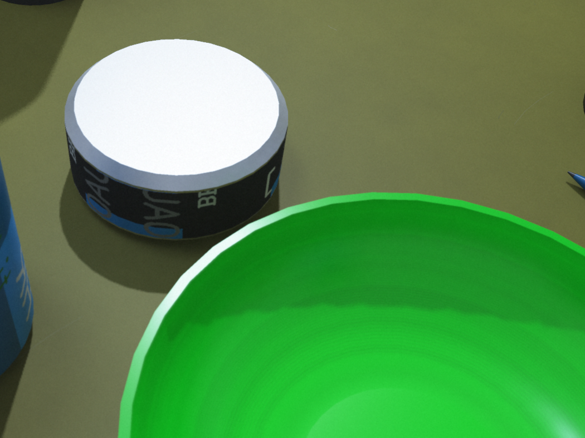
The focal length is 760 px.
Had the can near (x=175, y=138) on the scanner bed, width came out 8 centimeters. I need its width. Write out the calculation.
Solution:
Physical size = 8.0 cm (your figure)
There's nothing to calculate: the width is 8.0 cm.
